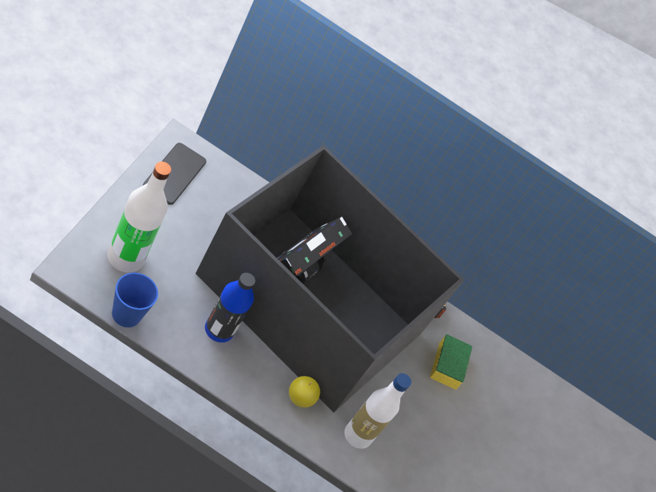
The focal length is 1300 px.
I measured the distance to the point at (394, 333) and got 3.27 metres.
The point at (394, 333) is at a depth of 3.27 metres.
